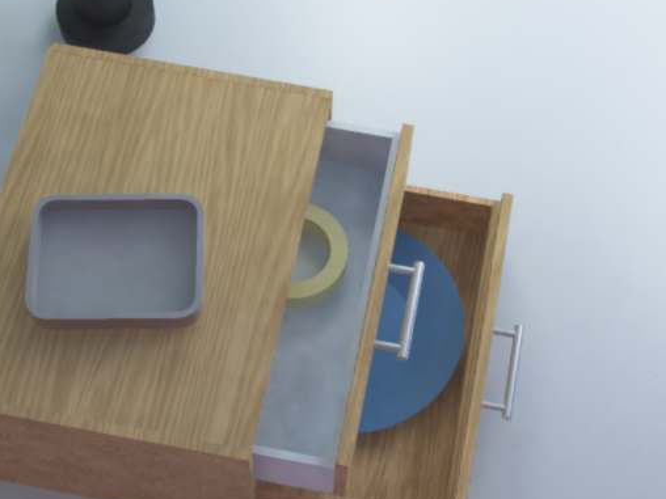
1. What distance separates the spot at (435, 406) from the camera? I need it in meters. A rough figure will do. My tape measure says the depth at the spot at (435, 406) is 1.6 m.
1.6 m.
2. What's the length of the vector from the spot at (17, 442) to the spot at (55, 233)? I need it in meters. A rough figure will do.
About 0.2 m.
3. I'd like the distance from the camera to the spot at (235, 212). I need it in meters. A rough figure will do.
About 1.5 m.
